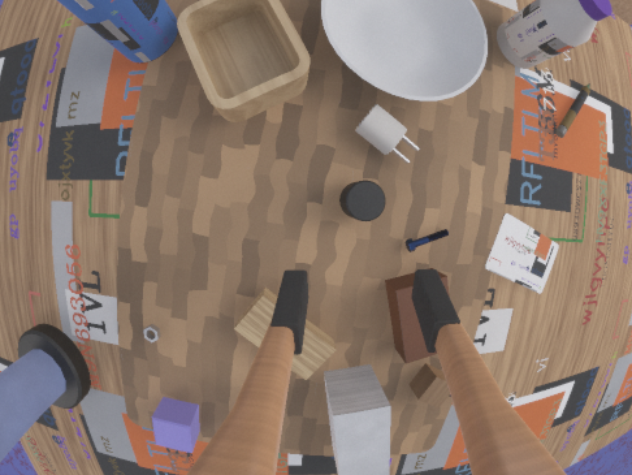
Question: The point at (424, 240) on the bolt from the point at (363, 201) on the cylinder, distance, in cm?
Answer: I'd say 6.6 cm.

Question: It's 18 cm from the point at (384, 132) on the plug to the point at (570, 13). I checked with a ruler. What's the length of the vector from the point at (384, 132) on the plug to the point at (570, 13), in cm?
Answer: It comes to 18 cm.

